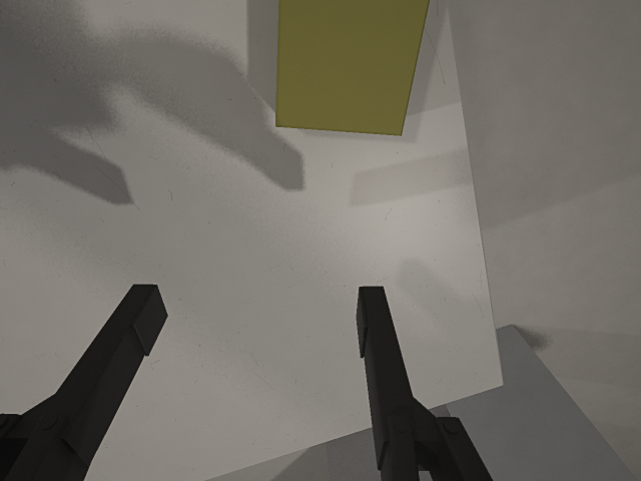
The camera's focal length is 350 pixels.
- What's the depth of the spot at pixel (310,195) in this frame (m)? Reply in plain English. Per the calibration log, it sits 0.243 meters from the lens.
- 0.243 meters from the camera.
